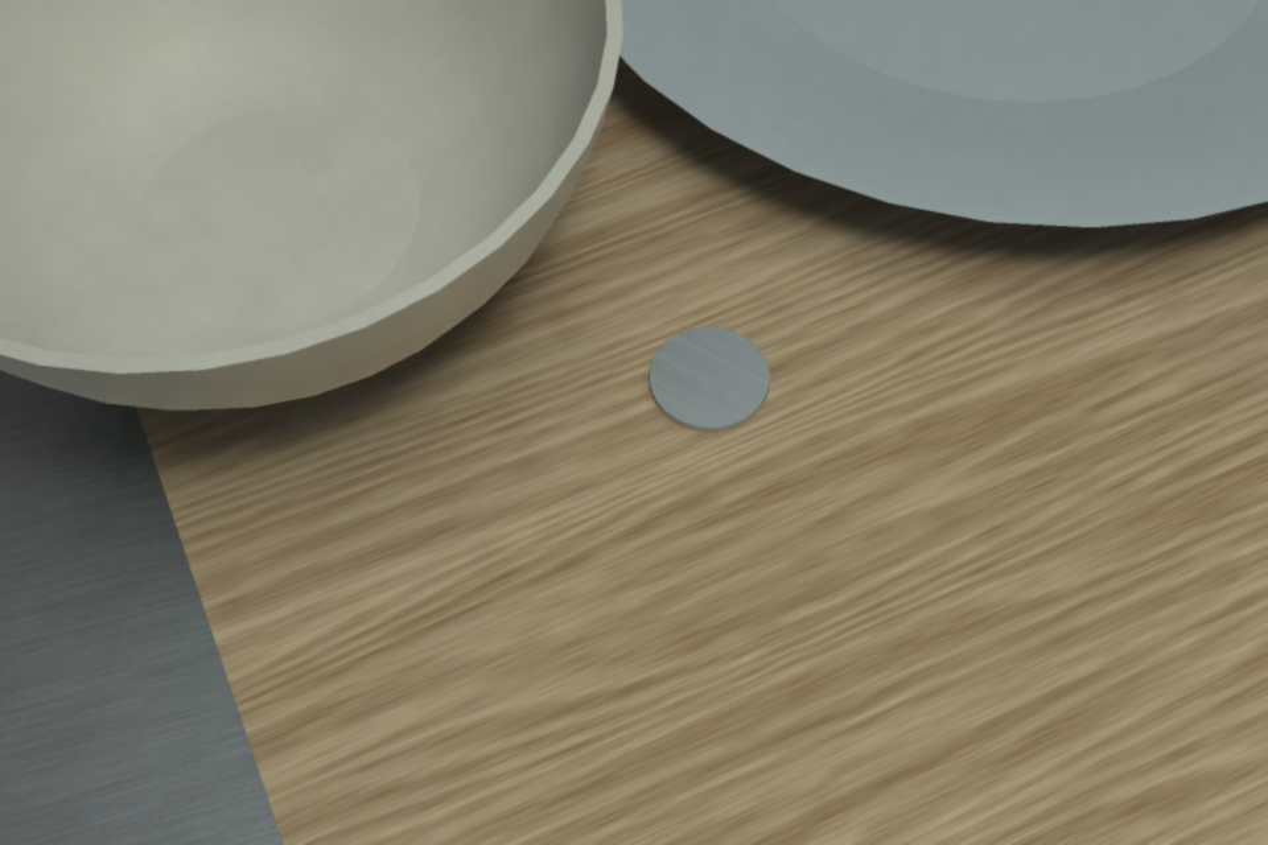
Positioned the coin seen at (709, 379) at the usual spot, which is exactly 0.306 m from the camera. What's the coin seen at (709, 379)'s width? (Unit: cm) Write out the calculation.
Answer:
Distance ≈ 30.6 cm (your figure)
Edges: (649, 379), (769, 379)
Span in pixels = 769 − 649 = 120 px
Focal length ≈ 1480 px
Real span = distance × span in pixels ÷ focal length = 30.6 × 120 ÷ 1480 = 2.5 cm
